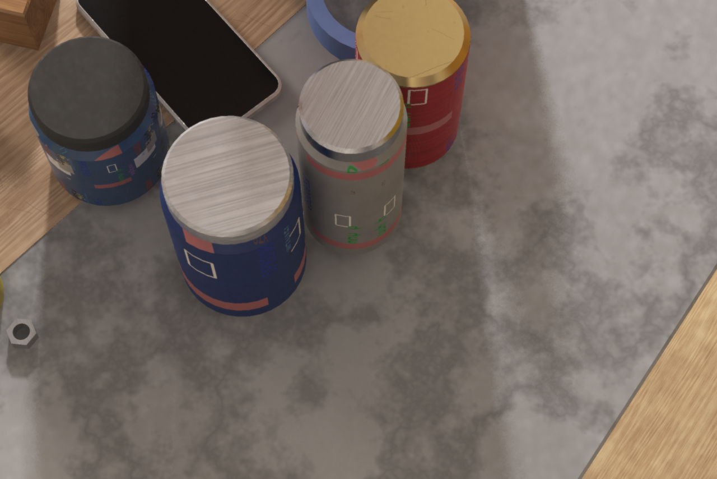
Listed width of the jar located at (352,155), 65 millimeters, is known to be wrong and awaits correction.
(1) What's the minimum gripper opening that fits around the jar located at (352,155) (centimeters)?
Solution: Something like 5.9cm.
